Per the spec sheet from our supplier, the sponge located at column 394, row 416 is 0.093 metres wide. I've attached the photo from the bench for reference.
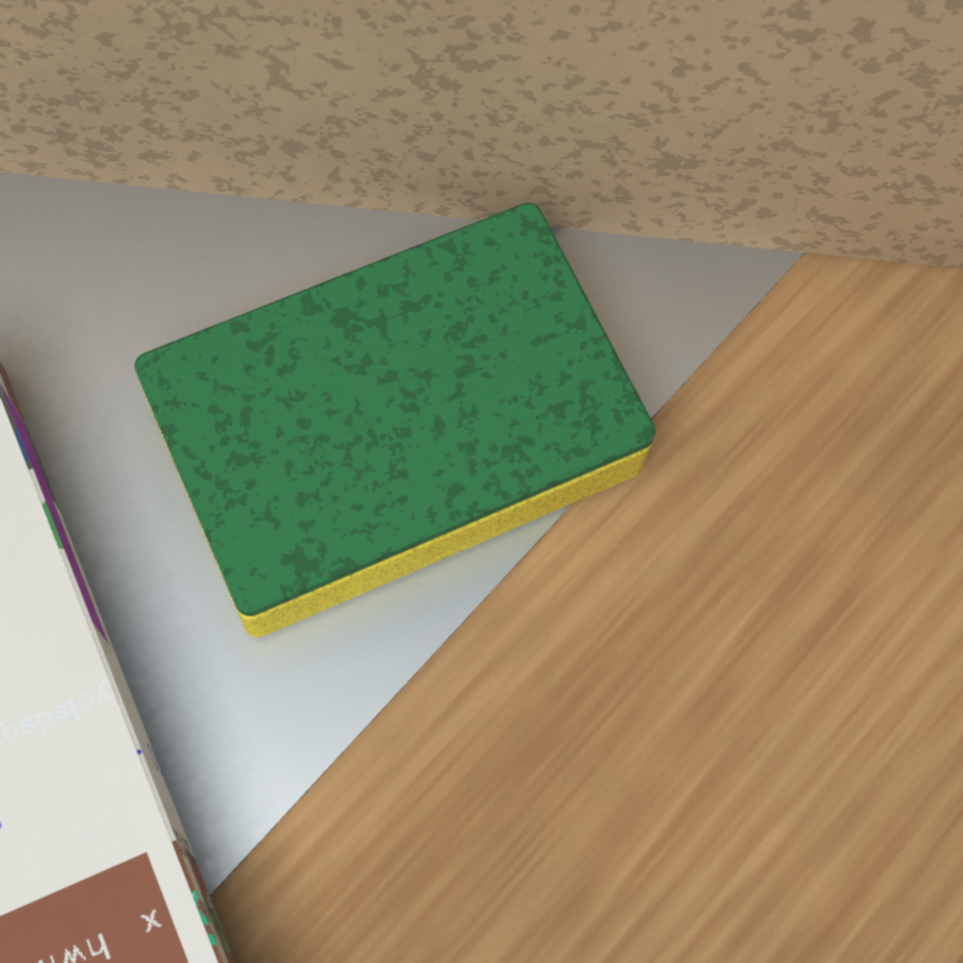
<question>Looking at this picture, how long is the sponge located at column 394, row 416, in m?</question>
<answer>0.135 meters</answer>
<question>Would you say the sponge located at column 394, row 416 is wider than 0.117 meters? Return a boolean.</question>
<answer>false</answer>
